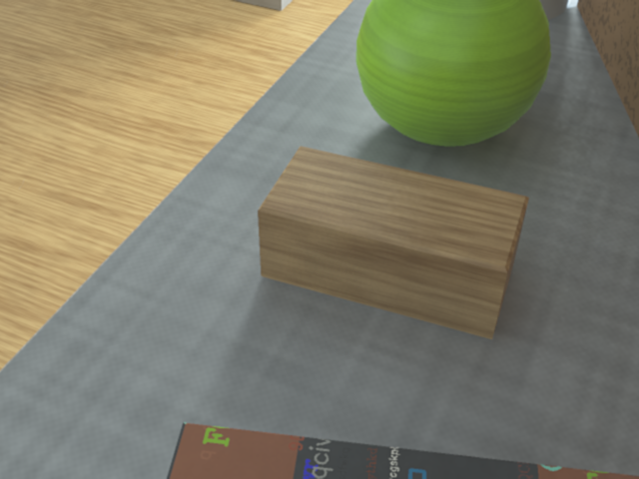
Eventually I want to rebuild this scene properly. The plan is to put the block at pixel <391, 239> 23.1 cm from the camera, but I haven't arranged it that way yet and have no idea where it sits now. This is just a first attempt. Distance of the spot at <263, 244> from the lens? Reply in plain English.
Looks like 22.2 cm.
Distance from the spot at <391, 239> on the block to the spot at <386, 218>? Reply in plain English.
approx 0.8 cm
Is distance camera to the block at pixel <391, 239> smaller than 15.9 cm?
no
